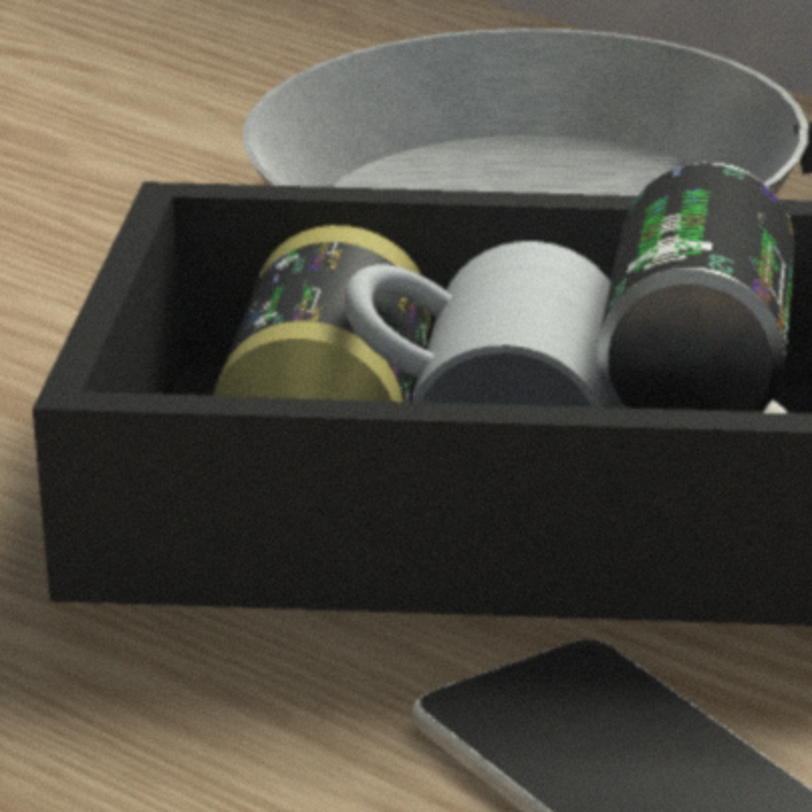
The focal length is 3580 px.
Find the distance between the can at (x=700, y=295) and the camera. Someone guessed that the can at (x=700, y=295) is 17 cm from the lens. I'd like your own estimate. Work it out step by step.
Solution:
True span ~ 6.4 cm
Endpoints: (611, 281), (789, 296)
Span in the image = sqrt((789 - 611)**2 + (296 - 281)**2) = 179 px
Distance from the camera = focal length * true span / span in the image = 3580 * 6.4 / 179 = 128.0 cm
